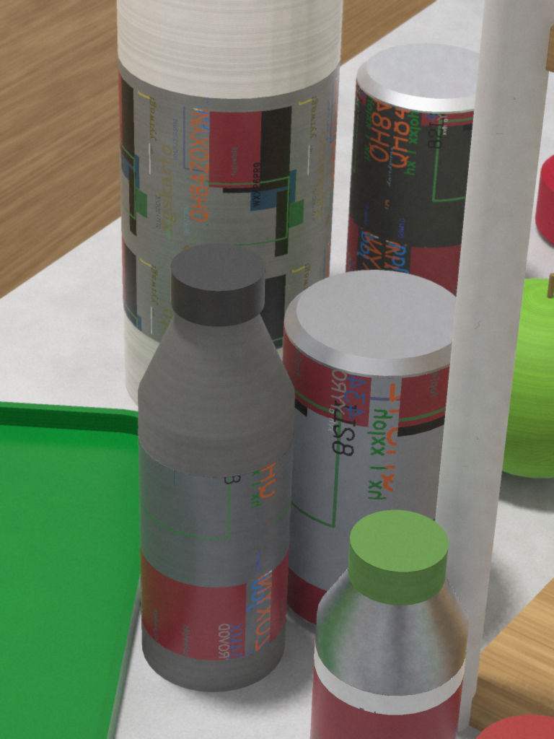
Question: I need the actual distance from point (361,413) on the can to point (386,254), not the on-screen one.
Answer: approx. 8.4 inches

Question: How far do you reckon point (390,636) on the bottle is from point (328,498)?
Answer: approx. 3.6 inches

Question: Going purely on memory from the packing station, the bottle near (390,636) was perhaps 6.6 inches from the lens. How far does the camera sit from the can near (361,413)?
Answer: approx. 24.3 inches

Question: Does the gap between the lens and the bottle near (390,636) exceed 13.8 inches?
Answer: yes

